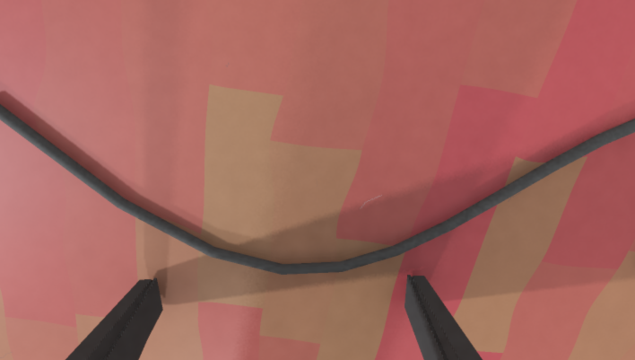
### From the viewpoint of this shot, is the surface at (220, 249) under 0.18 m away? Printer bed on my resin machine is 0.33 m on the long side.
yes

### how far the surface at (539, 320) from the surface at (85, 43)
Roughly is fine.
0.18 m

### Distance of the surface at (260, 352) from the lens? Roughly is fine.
0.14 m

